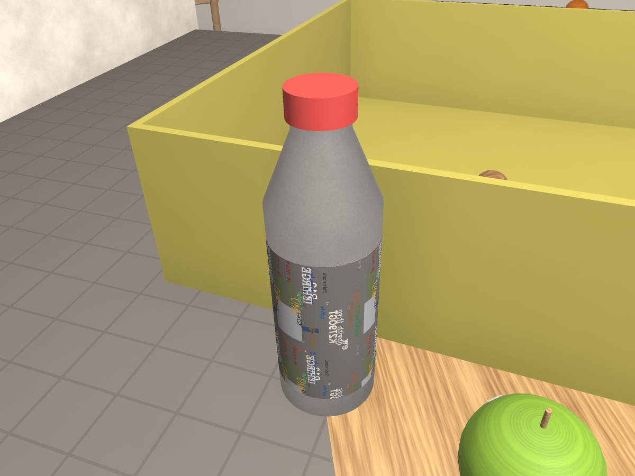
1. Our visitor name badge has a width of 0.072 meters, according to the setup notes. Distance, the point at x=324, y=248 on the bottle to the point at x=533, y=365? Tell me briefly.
My estimate is 0.157 meters.
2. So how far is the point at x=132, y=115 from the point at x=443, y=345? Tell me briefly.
It comes to 0.501 meters.
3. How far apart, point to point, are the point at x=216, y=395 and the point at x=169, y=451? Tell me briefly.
Close to 0.039 meters.
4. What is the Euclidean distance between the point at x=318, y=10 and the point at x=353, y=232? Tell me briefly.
approx 3.871 meters
